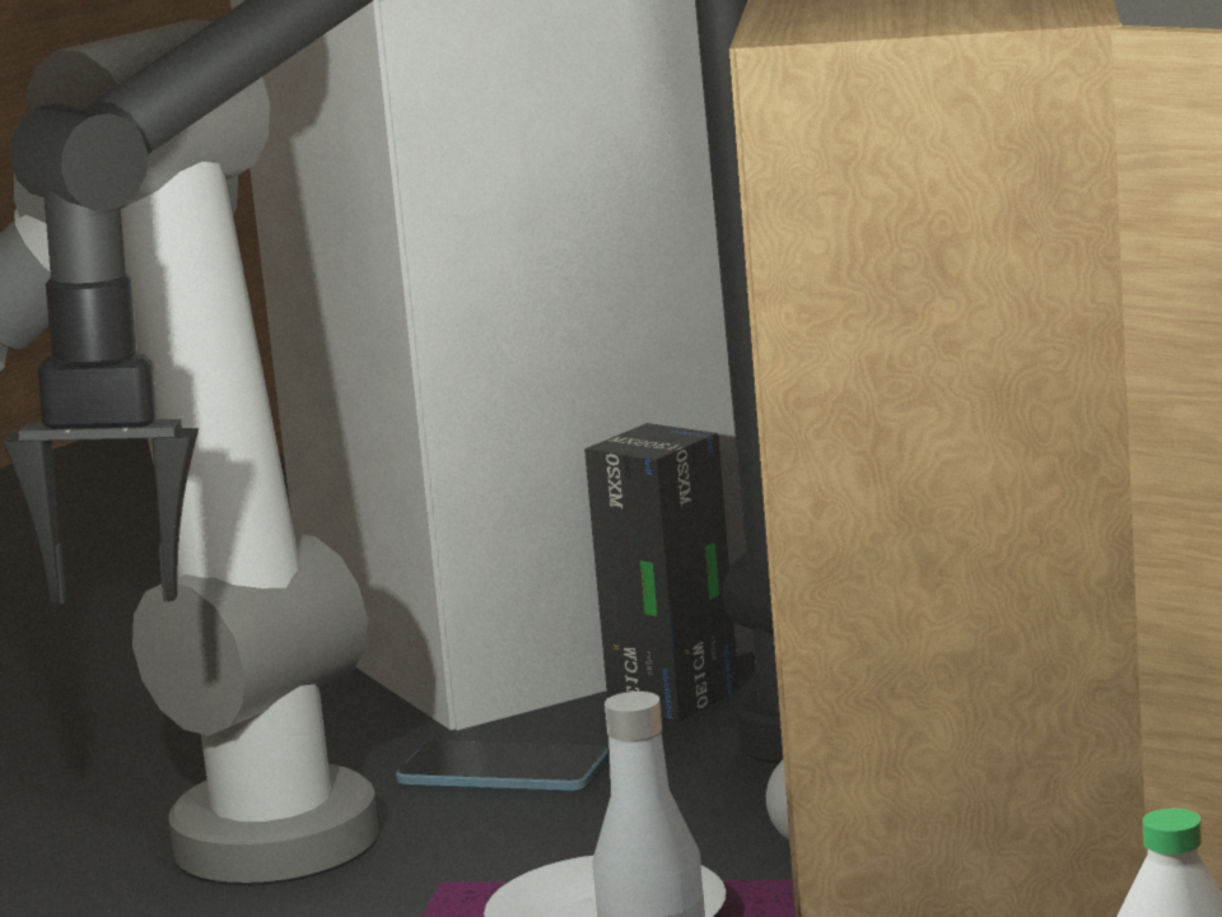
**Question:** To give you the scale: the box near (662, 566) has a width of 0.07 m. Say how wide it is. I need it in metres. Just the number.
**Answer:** 0.07

